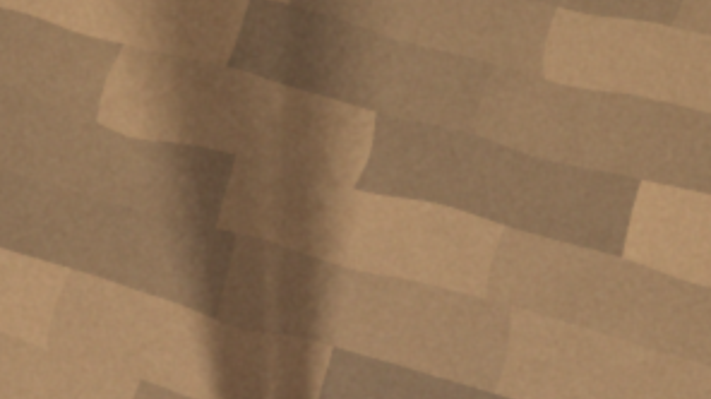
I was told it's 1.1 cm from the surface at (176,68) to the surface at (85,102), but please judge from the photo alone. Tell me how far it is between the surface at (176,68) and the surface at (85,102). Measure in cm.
2
